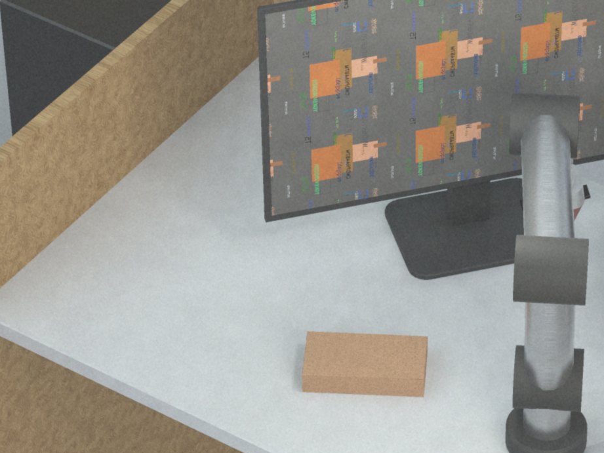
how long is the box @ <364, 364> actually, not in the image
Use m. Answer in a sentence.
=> It comes to about 0.16 m.
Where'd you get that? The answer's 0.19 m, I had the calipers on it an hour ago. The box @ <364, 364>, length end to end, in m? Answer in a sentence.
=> It's 0.19 m, as stated.
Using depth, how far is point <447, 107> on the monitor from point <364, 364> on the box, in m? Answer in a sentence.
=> I get 0.43 m.
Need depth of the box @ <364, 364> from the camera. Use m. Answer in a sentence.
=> The depth is 5.34 m.
